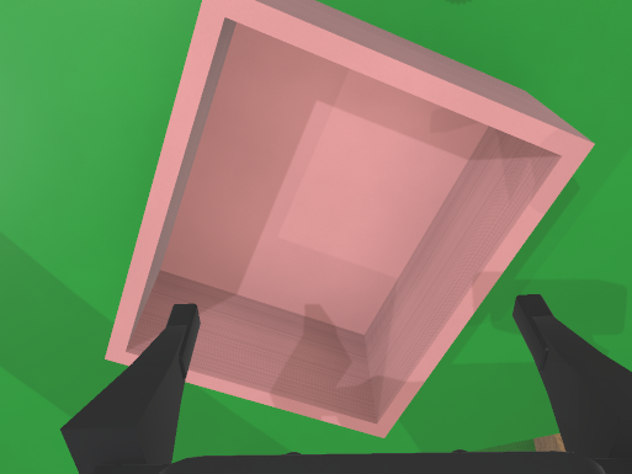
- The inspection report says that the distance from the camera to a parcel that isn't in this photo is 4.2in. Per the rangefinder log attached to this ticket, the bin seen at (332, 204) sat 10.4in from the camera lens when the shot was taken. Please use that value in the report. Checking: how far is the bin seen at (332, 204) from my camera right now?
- 10.4in
